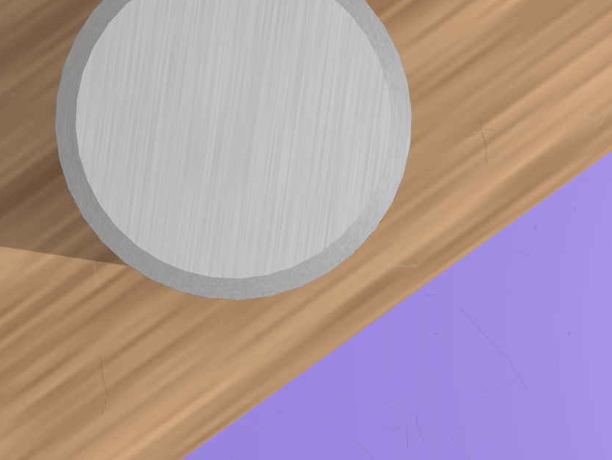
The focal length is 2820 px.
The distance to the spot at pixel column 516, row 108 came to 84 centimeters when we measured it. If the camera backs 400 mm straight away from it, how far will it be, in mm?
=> 1240 mm
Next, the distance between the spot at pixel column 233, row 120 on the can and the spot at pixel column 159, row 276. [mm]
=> 42 mm
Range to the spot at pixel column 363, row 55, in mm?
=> 679 mm
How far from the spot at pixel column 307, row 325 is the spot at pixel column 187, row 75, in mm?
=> 176 mm
